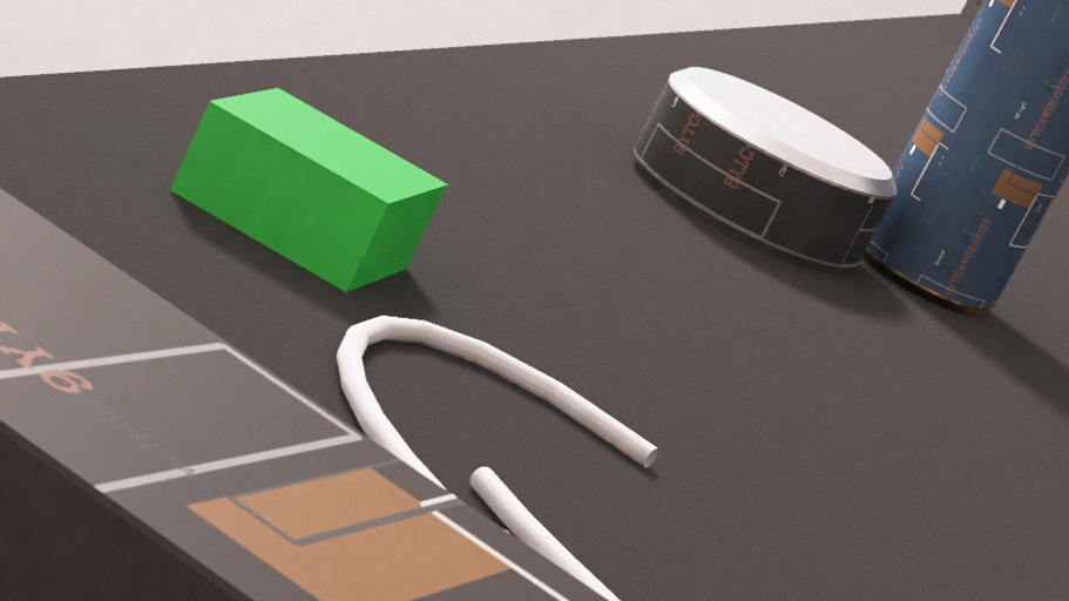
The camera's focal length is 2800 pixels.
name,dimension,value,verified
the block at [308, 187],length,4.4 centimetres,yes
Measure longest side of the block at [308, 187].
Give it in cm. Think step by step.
Actual span ≈ 4.4 cm (given)
No estimate is needed, so the answer is 4.4 cm.
